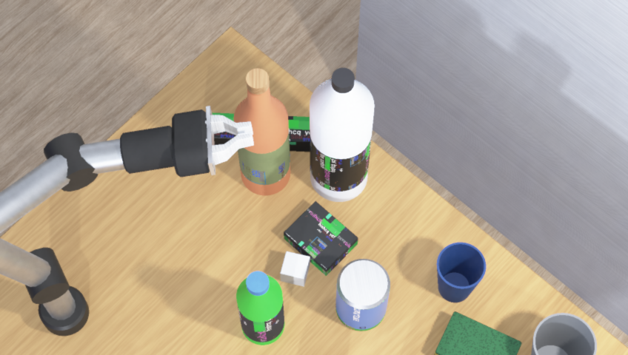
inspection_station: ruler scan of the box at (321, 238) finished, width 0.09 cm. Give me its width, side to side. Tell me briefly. 0.09 cm can't be right. It looks like about 0.09 m.
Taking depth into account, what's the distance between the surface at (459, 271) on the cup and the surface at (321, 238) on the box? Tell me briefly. I get 0.21 m.
